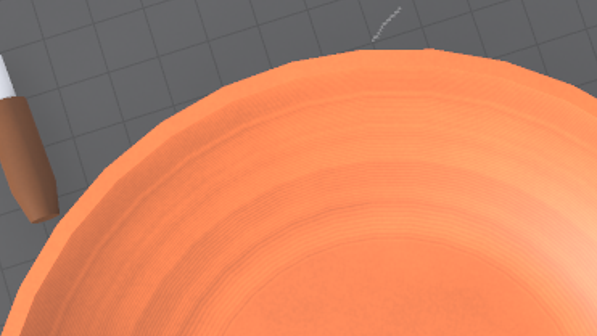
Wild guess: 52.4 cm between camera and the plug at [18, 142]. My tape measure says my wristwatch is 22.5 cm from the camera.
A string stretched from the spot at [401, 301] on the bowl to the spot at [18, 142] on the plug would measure 8.4 cm.
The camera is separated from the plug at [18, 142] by 18 cm.
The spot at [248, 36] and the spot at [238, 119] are 3.5 cm apart.
